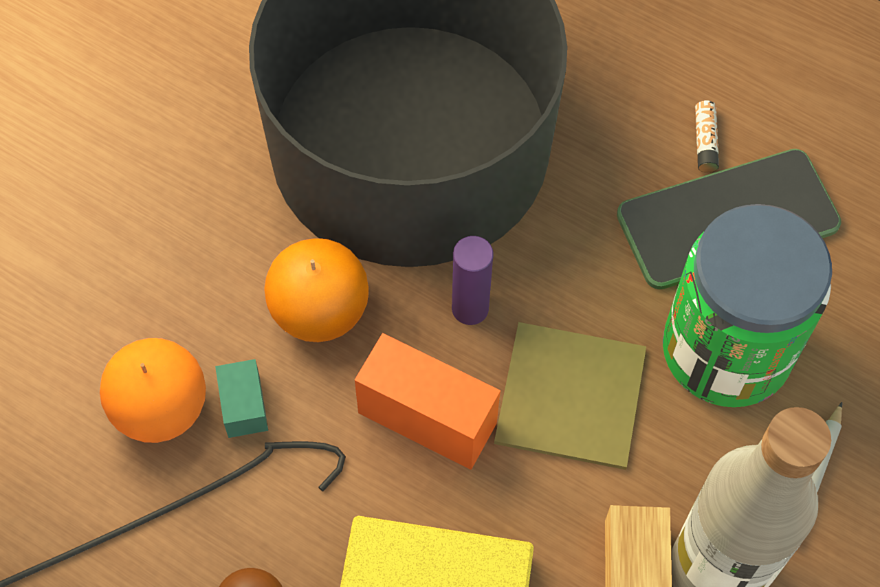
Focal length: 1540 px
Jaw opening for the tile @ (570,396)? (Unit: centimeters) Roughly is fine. about 8 centimeters
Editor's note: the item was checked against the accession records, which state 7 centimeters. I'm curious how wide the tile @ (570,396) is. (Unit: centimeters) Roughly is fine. 7 centimeters
